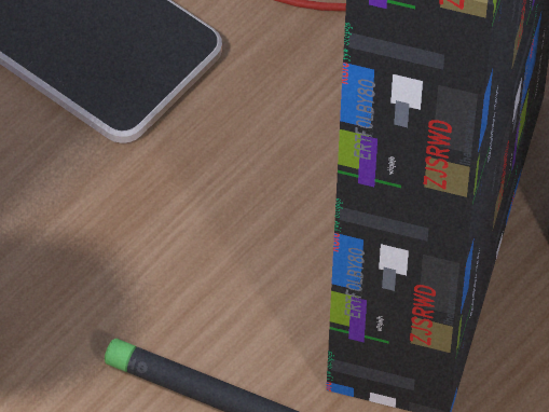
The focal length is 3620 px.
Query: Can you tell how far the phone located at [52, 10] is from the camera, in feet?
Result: roughly 5.3 feet
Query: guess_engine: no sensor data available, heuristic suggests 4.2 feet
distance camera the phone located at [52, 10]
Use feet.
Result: roughly 5.3 feet
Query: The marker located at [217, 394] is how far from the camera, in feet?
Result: roughly 5 feet
